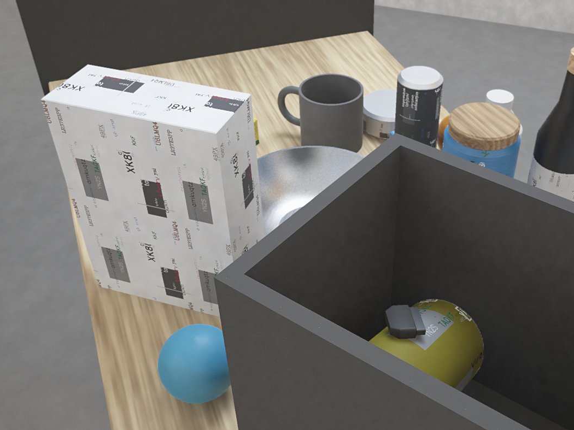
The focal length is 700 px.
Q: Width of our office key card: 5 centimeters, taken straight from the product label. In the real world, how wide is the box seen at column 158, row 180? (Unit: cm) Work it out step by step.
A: Distance from the camera ≈ 64.5 cm
Edge pixels: (64, 174), (261, 210)
Apparent size = √((261 − 64)² + (210 − 174)²) = 200 px
Physical size = distance from the camera × apparent size ÷ focal length = 64.5 × 200 ÷ 700 = 18.4 cm
